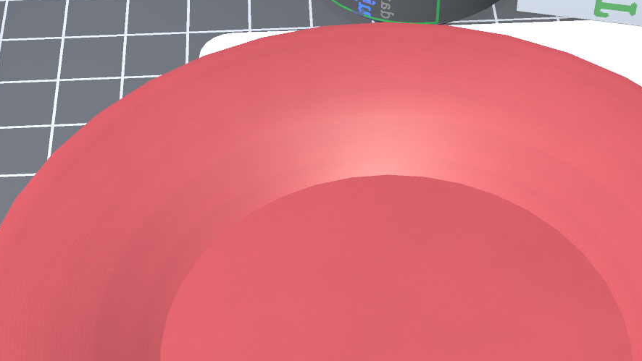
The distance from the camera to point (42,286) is 0.3 m.
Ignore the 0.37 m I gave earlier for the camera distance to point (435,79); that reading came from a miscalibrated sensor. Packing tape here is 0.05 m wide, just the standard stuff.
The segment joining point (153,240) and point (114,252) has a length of 0.01 m.
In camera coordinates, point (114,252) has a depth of 0.31 m.
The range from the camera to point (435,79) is 0.34 m.
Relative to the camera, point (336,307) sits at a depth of 0.31 m.
